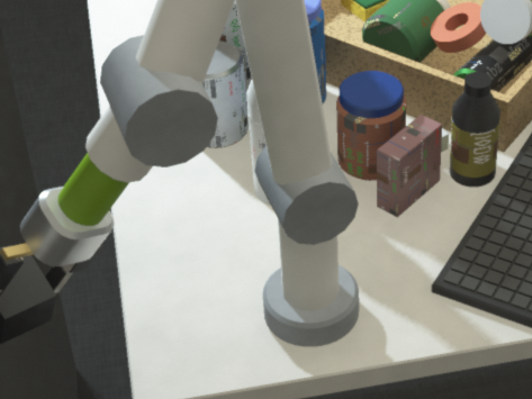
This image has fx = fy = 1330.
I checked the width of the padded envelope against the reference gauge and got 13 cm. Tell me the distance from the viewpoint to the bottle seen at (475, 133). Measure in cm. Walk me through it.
Real size: about 5.3 cm
Edge pixels: (451, 128), (498, 131)
Size in pixels = sqrt((498 - 451)^2 + (131 - 128)^2) = 47 px
Depth = focal length * real size / size in pixels = 1330 * 5.3 / 47 = 150.0 cm
